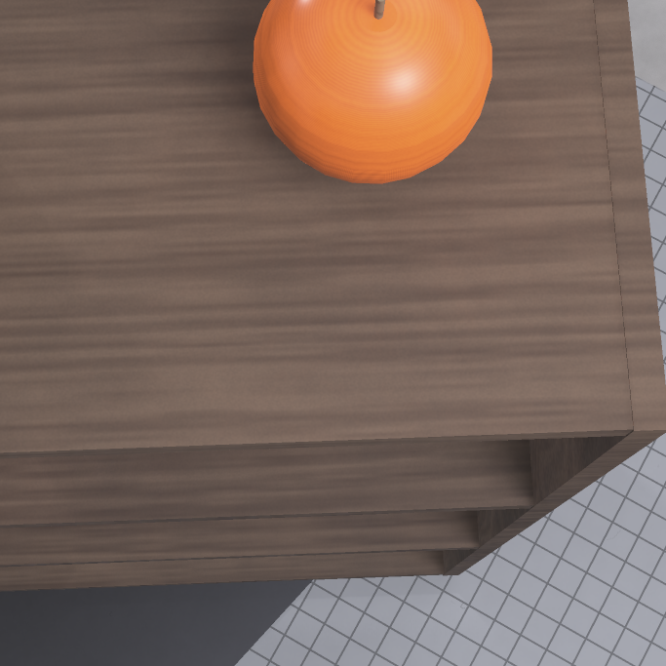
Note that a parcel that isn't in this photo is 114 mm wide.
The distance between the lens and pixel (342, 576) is 921 mm.
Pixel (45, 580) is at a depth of 915 mm.
